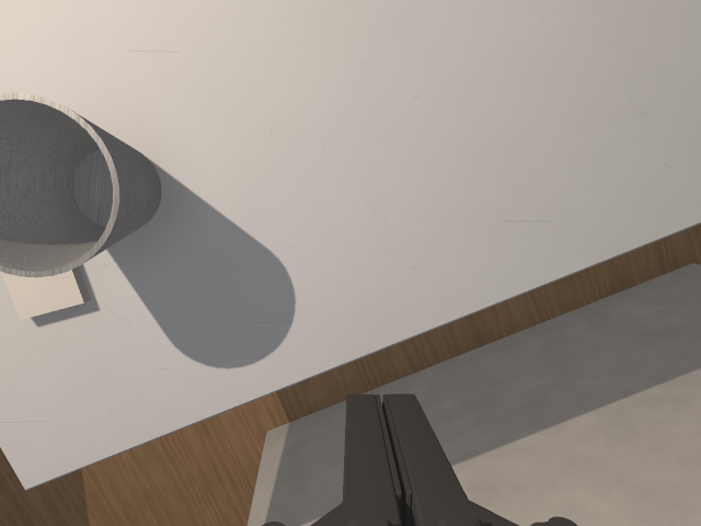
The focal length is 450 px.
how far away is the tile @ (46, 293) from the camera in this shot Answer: That's 309 millimetres.
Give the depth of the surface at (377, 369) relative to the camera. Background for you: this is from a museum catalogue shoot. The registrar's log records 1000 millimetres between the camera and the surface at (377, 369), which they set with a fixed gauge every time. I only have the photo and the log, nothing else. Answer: You said it's 1000 millimetres.
